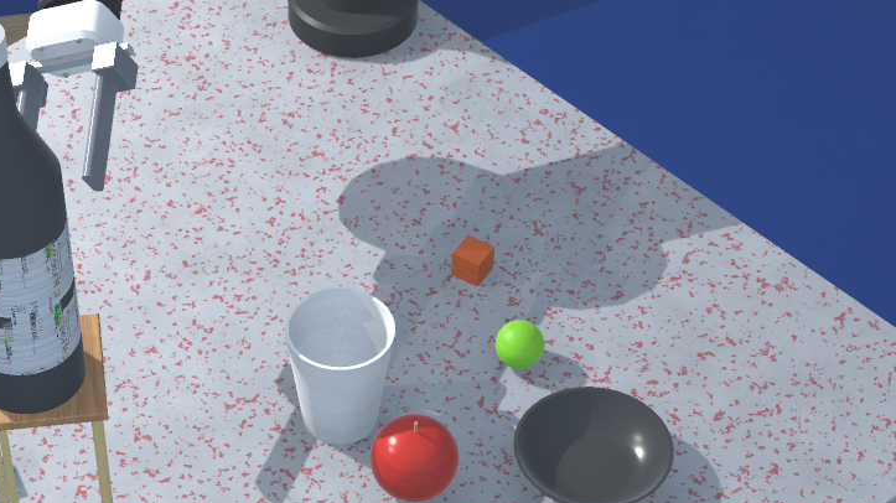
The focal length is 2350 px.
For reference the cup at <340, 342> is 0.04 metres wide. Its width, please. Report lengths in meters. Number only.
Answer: 0.04
